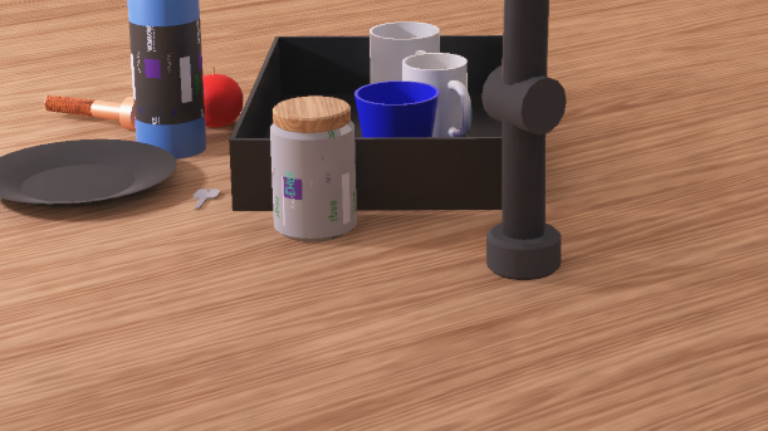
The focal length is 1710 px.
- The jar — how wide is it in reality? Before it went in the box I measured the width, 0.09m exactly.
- 0.09m
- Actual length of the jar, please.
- Approx. 0.16m
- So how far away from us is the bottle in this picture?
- Approx. 2.1m
